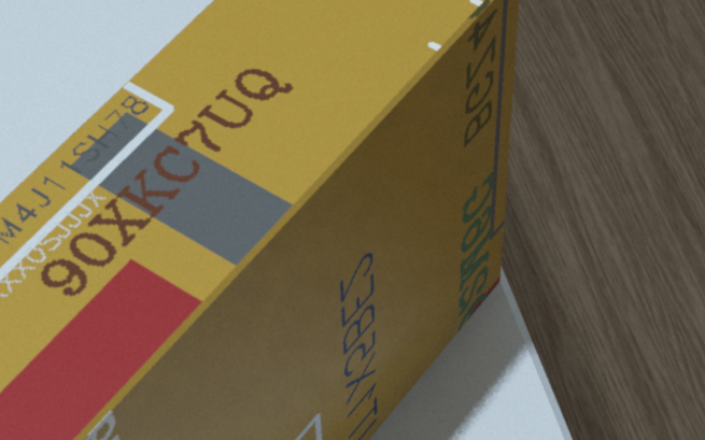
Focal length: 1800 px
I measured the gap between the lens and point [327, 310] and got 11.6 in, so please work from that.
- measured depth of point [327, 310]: 11.6 in
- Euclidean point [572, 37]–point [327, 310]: 45.4 in
